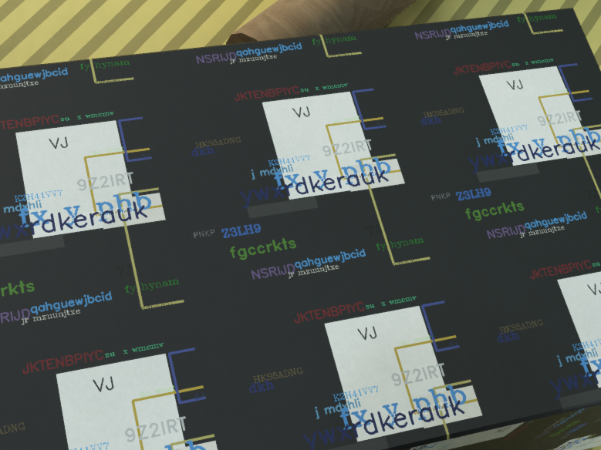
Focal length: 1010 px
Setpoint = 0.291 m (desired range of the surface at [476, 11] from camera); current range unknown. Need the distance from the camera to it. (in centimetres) 32.9 cm
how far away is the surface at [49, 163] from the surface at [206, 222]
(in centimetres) 3.4 cm
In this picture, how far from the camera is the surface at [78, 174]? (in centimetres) 20.8 cm
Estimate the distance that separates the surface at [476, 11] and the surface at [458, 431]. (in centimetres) 17.3 cm
